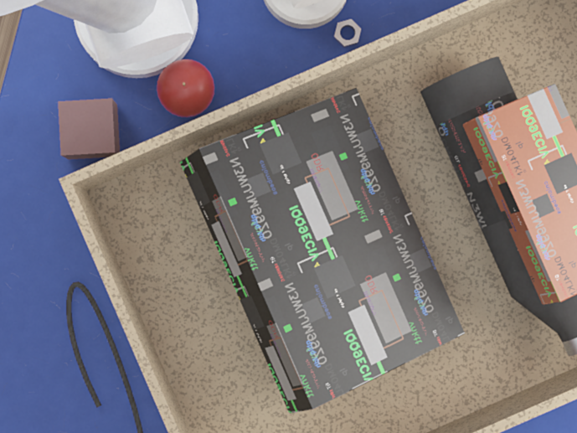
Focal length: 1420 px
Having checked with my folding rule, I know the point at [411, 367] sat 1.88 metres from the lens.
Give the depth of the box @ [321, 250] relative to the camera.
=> 1.76 metres
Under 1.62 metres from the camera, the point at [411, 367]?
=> no
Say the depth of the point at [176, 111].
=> 1.84 metres
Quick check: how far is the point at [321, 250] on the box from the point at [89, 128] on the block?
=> 0.34 metres
